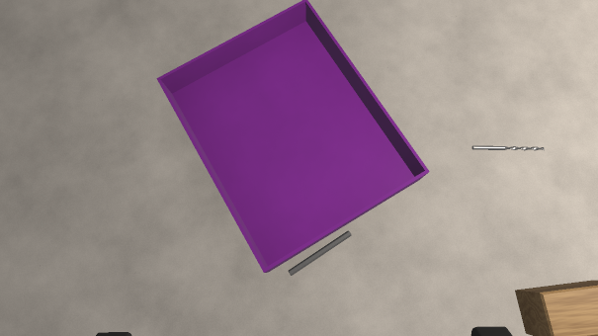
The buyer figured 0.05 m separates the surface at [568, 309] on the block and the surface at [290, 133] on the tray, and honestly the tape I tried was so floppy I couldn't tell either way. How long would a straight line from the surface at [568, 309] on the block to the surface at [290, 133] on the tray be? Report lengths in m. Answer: 0.25 m
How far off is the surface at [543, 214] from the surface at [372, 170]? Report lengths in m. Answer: 0.15 m
